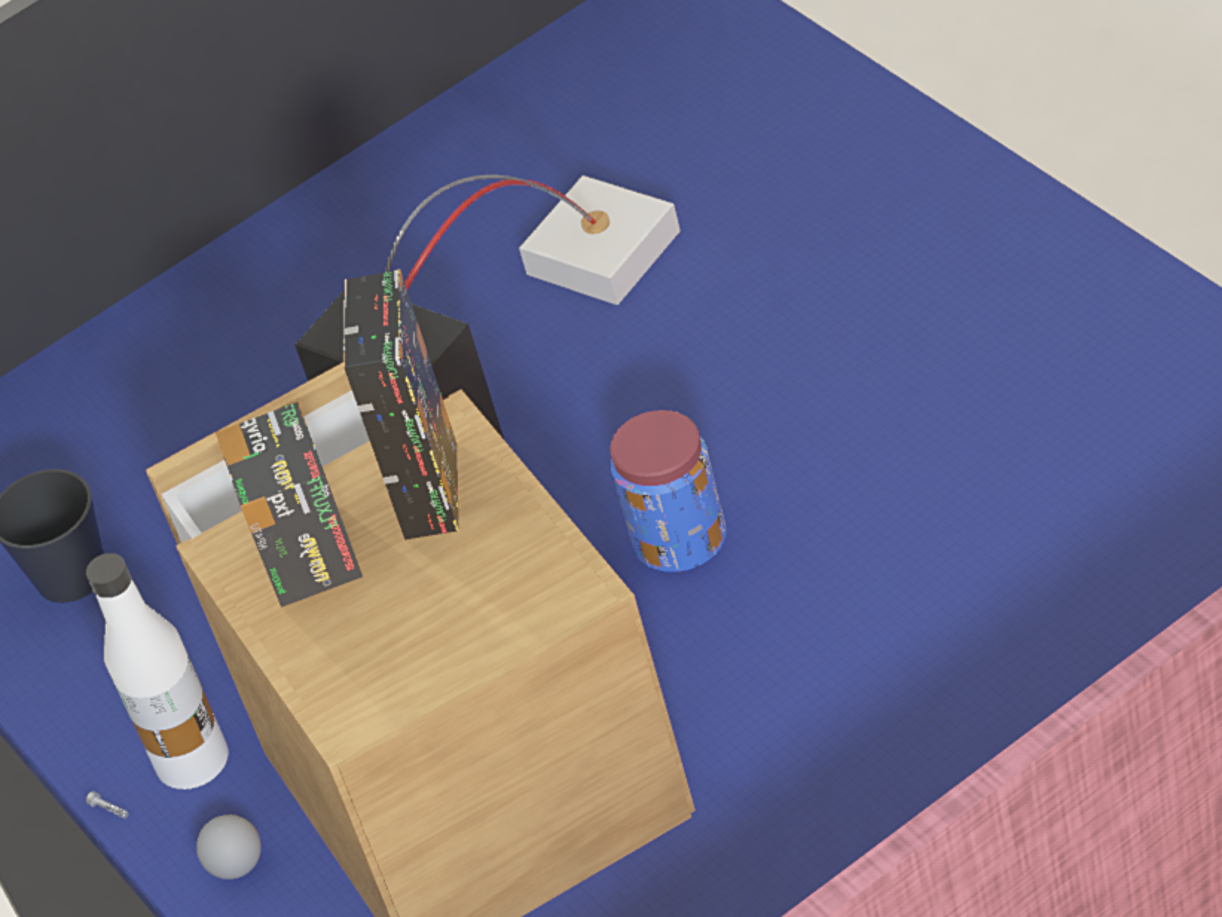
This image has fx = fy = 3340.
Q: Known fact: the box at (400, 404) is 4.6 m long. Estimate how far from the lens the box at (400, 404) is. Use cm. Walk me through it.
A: 4.6 m can't be right, so I'll go by the picture.
Real size: about 19.9 cm
Endpoints: (358, 277), (442, 533)
Apparent size = sqrt((442 - 358)^2 + (533 - 277)^2) = 269 px
Distance from the camera = focal length * real size / apparent size = 3340 * 19.9 / 269 = 247.1 cm
